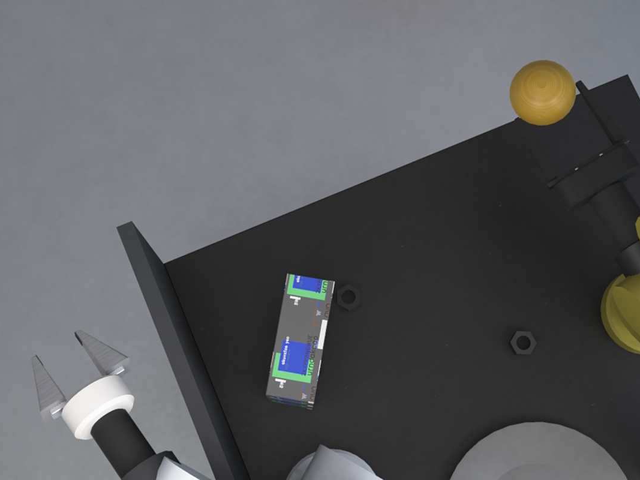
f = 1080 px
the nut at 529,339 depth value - 1.5 m
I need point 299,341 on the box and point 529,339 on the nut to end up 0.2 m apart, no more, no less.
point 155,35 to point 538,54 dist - 0.9 m
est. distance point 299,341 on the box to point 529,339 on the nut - 0.4 m
